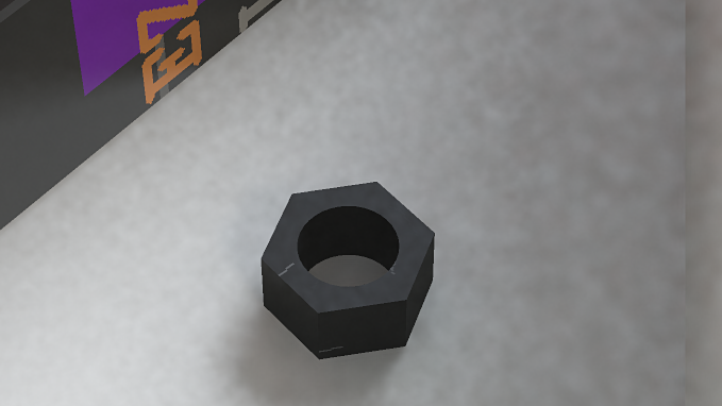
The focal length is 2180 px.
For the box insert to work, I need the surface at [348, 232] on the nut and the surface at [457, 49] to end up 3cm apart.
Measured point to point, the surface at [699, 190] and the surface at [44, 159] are 9cm apart.
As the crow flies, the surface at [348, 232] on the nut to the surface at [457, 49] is 4cm.
